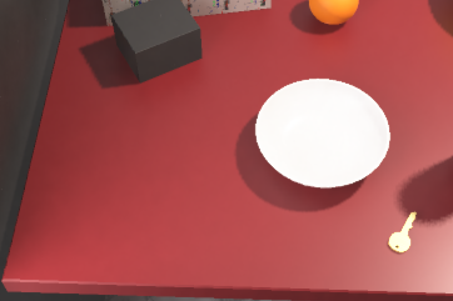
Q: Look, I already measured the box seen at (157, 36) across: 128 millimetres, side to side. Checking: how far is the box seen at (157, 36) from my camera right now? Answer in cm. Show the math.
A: Physical span ~ 12.8 cm, as given
Edges: (120, 51), (194, 21)
Apparent span = sqrt((194 - 120)**2 + (51 - 21)**2) = 80 px
Focal length ~ 780 px
Distance = focal length * physical span / apparent span = 780 * 12.8 / 80 = 124.8 cm
